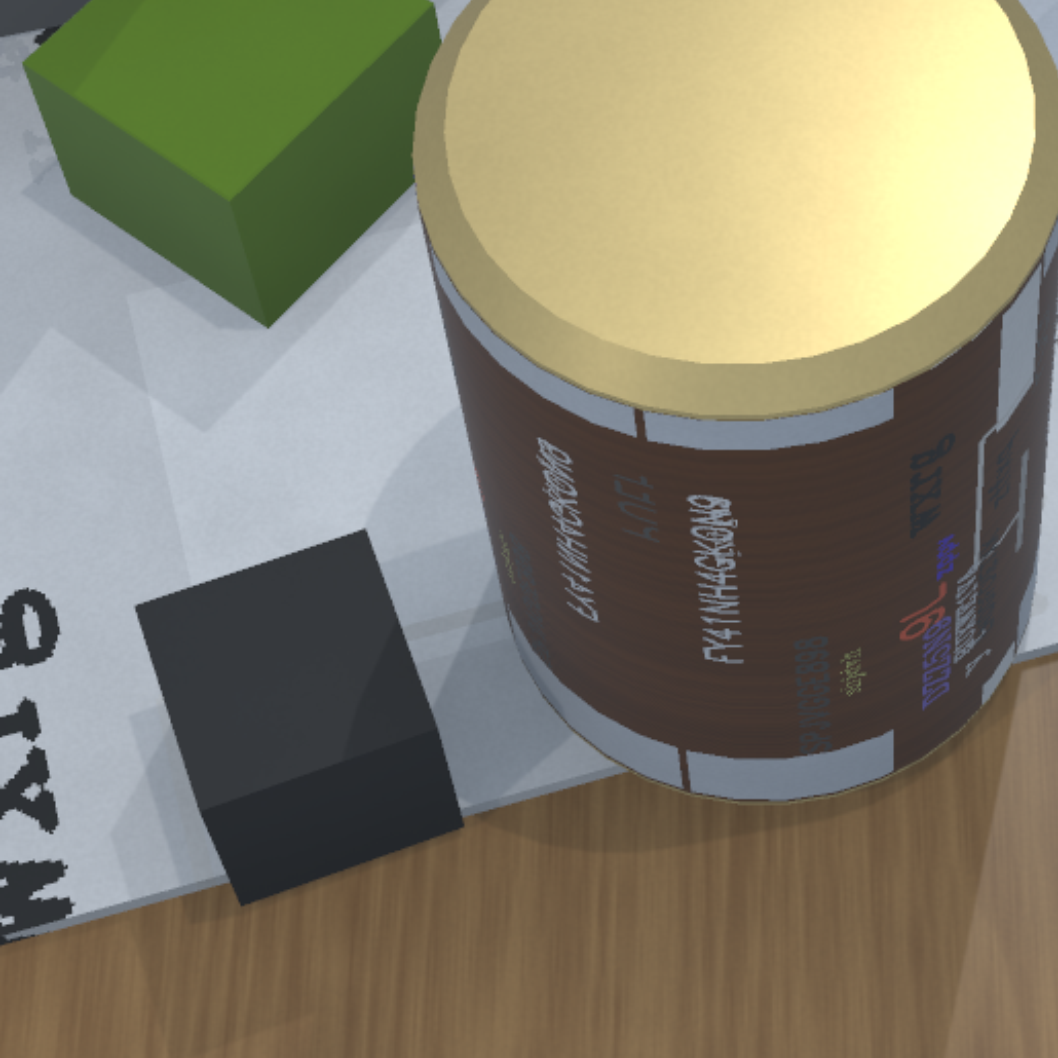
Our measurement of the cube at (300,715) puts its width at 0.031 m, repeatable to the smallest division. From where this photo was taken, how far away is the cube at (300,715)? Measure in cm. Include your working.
Actual size = 3.1 cm, as given
Opposite edges: (183, 757), (419, 678)
Apparent size = √((419 − 183)² + (757 − 678)²) = 249 px
Focal length ≈ 3340 px
Distance = focal length × actual size ÷ apparent size = 3340 × 3.1 ÷ 249 = 41.6 cm
